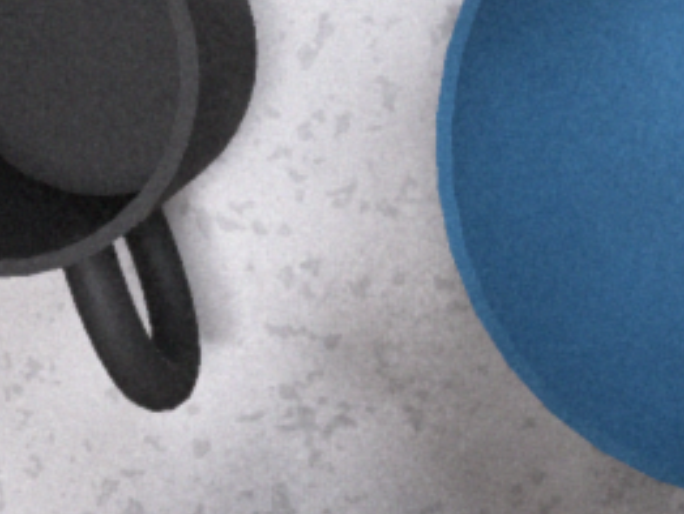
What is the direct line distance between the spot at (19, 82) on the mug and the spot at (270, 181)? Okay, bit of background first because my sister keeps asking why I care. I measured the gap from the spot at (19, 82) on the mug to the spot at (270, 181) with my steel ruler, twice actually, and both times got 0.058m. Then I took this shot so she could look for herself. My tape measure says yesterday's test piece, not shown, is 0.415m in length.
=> 0.058m
